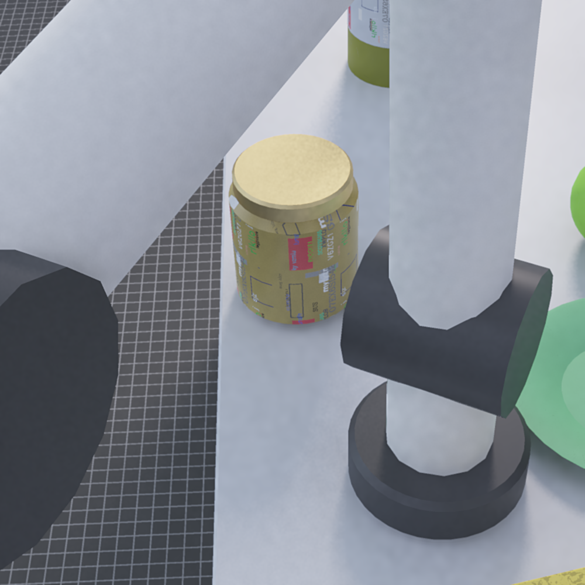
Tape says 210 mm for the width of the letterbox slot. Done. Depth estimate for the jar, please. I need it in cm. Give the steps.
Physical size: about 12.9 cm
Endpoints: (293, 134), (293, 323)
Size in the image = 323 - 134 = 189 px
Focal length: about 1190 px
Depth = focal length * physical size / size in the image = 1190 * 12.9 / 189 = 81.2 cm
